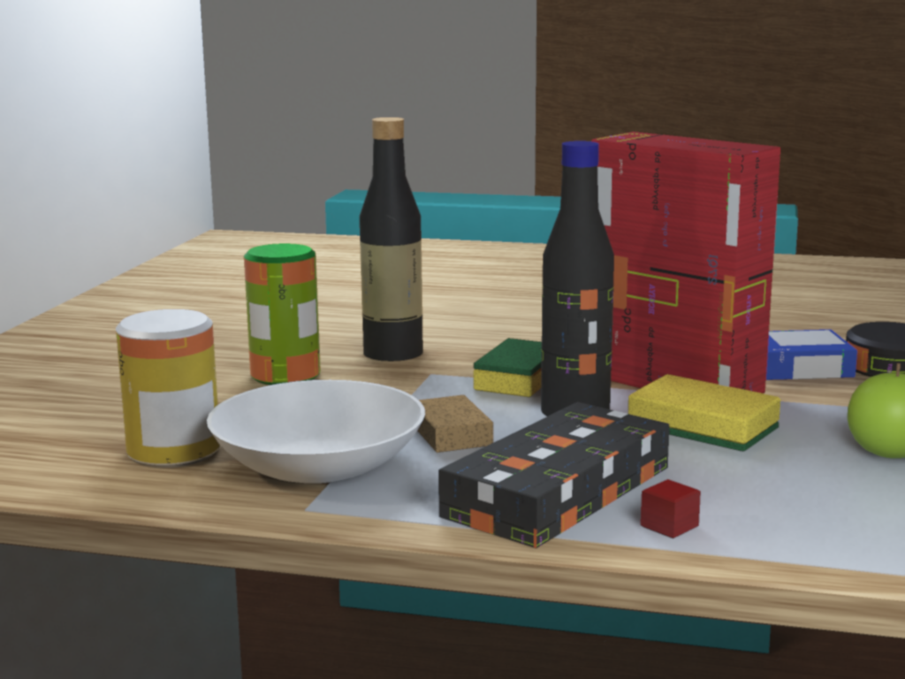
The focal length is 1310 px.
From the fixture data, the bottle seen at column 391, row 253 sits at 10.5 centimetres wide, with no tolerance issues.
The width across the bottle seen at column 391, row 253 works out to 10.5 centimetres.
